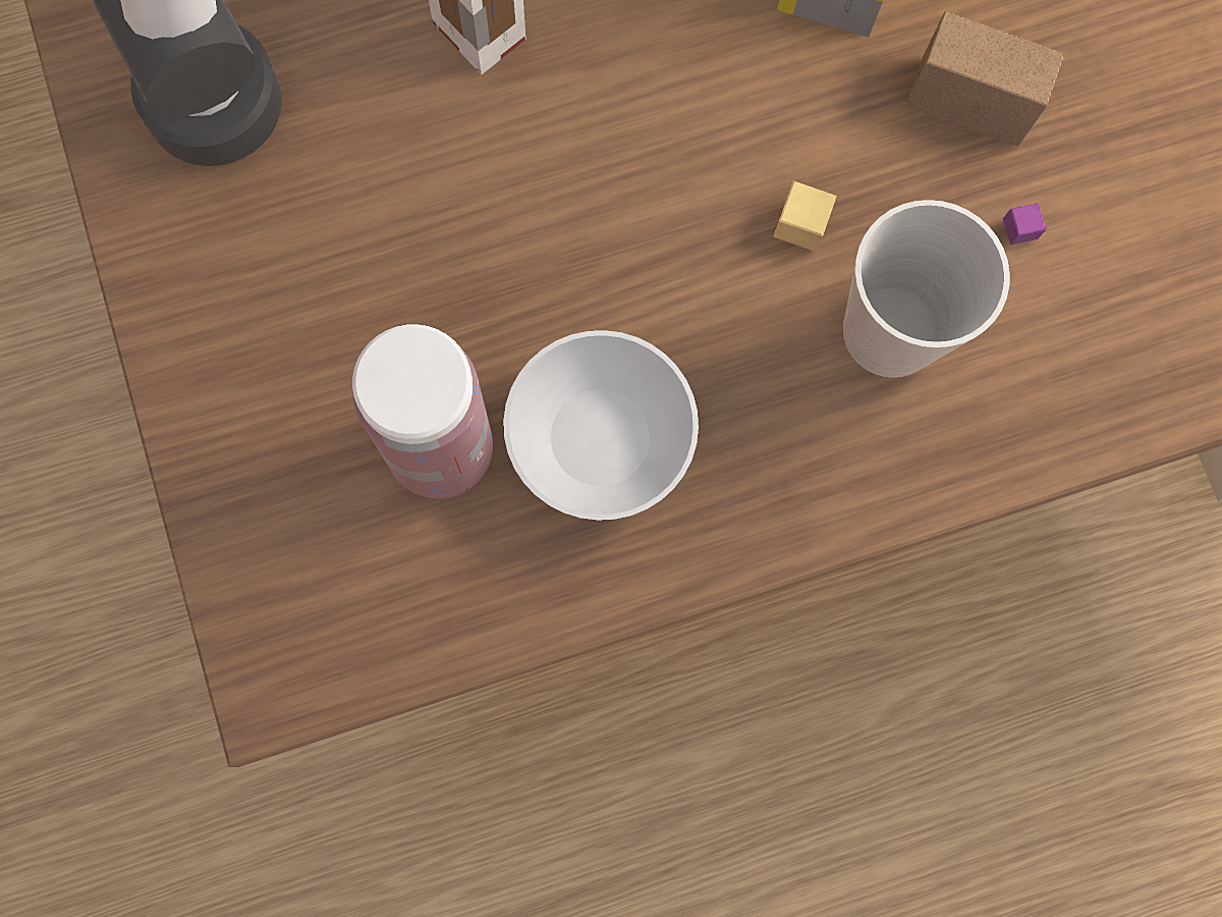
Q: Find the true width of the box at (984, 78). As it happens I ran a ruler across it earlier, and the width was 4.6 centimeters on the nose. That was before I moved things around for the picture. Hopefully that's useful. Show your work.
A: Physical size ≈ 4.6 cm, as given
Answer: 4.6 cm
